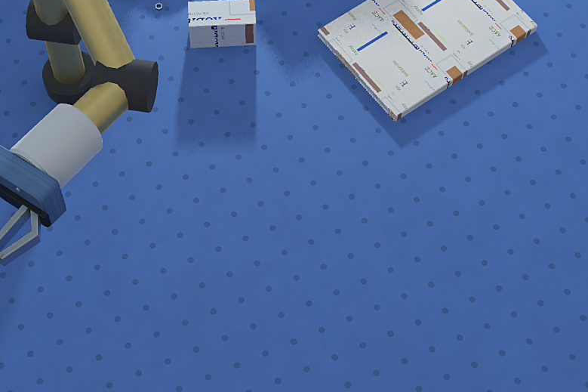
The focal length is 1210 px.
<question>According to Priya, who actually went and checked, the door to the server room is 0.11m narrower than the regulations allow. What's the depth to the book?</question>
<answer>1.63m</answer>
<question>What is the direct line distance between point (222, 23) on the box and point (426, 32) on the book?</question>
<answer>0.28m</answer>
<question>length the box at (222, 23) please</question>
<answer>0.09m</answer>
